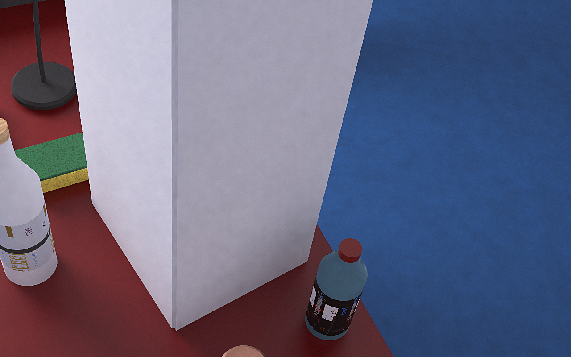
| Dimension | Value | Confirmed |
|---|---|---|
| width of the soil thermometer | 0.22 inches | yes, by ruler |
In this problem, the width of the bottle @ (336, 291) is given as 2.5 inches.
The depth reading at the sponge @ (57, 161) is 46.6 inches.
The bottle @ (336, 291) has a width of 2.5 inches.
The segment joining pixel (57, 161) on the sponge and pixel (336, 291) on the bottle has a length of 19.7 inches.
